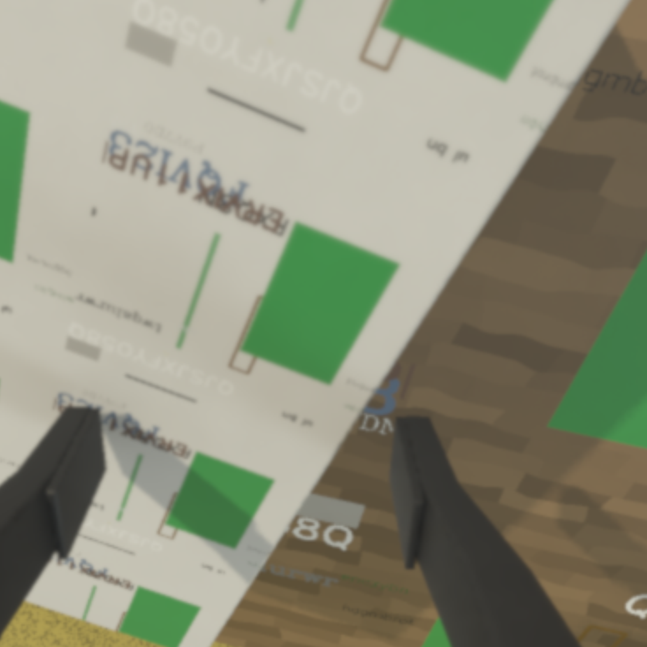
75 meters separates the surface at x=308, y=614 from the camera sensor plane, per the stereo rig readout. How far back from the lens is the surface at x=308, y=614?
Roughly 0.327 meters. The 75 meters figure must have the wrong number or unit.

